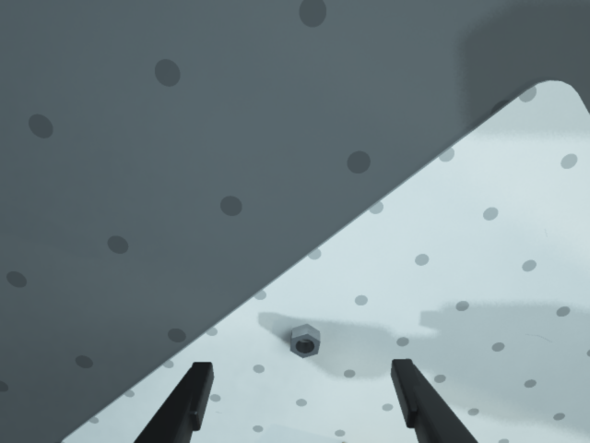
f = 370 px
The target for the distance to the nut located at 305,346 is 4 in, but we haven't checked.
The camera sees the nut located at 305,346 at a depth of 7 in.
